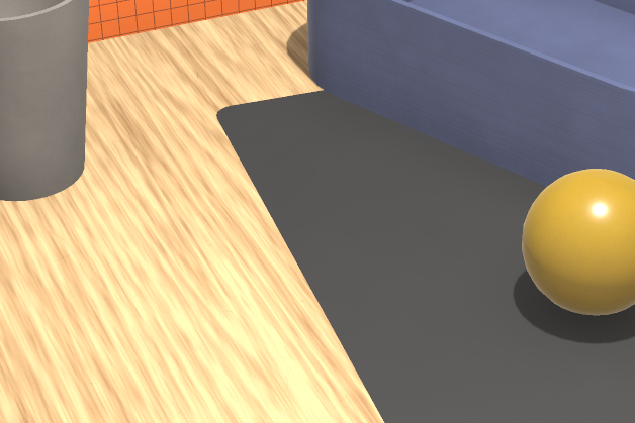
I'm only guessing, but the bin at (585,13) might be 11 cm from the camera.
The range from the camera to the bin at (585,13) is 103.6 cm.
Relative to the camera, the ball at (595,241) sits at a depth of 72.8 cm.
